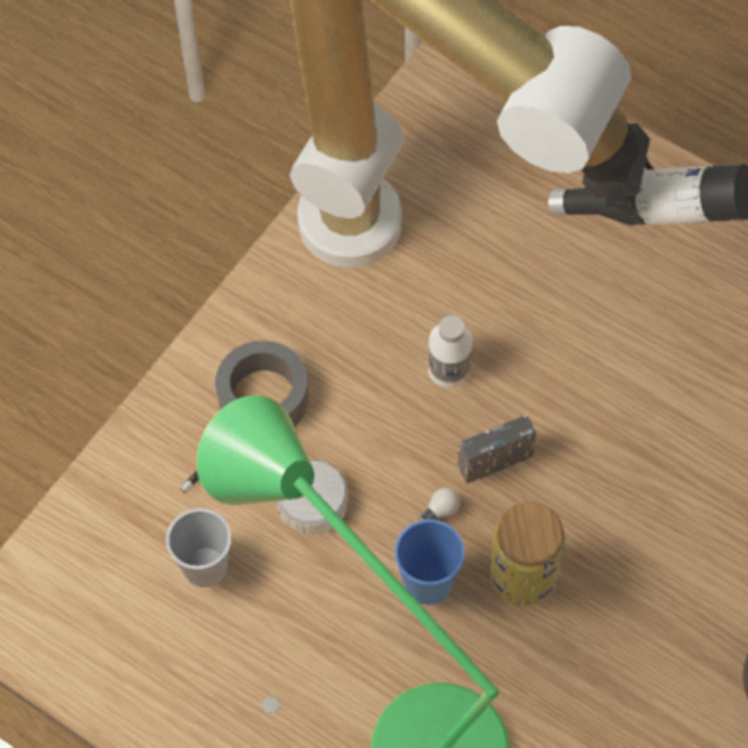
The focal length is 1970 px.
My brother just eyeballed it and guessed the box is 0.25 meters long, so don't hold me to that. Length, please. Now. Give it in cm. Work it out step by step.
Depth ≈ 232.1 cm
Edges: (459, 464), (535, 433)
Apparent size = √((535 - 459)² + (464 - 433)²) = 82 px
True size = depth · apparent size / focal length = 232.1 · 82 / 1970 = 9.7 cm
